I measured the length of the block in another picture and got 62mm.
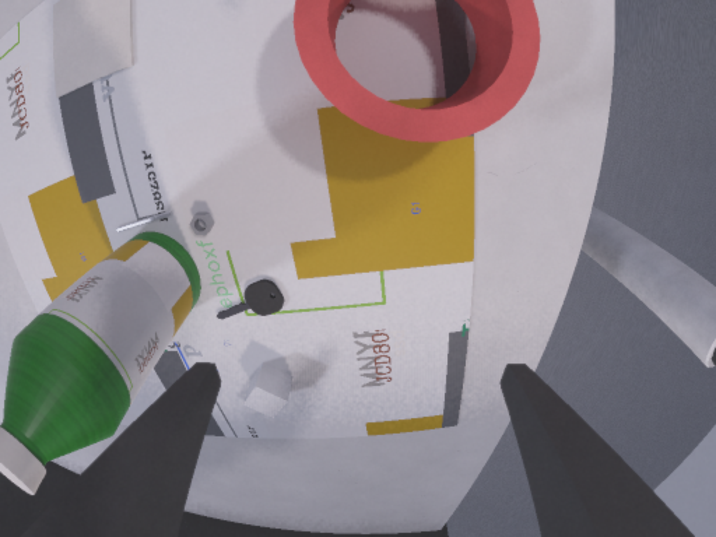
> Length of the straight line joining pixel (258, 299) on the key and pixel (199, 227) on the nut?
I get 61mm.
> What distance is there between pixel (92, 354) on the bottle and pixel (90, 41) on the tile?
Around 192mm, point to point.
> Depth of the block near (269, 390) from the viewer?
That's 227mm.
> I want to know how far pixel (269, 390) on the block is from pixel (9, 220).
My estimate is 287mm.
